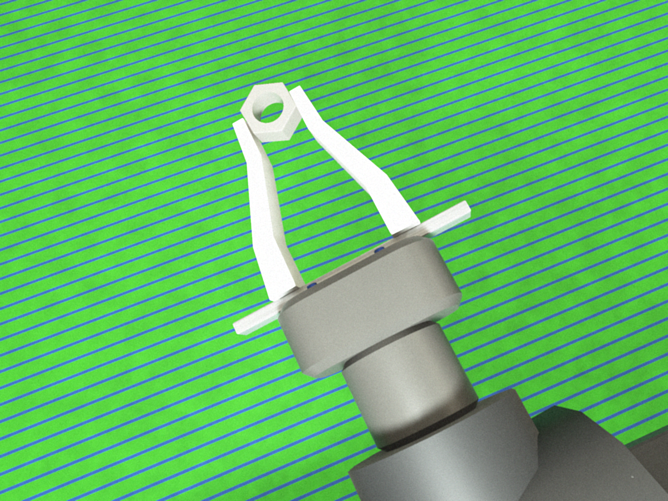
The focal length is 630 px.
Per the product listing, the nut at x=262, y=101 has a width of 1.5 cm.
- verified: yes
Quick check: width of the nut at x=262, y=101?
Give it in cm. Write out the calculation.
Actual size = 1.5 cm, as given
There's nothing to calculate: the width is 1.5 cm.
